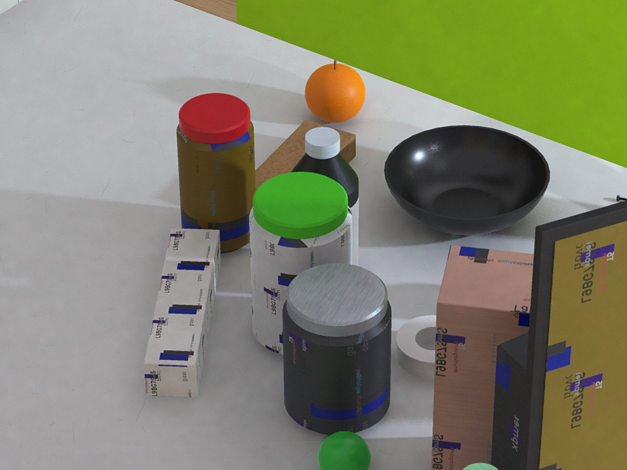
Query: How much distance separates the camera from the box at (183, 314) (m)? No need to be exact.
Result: 1.9 m
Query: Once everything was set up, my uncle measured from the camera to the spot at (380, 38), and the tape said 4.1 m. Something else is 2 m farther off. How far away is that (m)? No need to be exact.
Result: 6.1 m
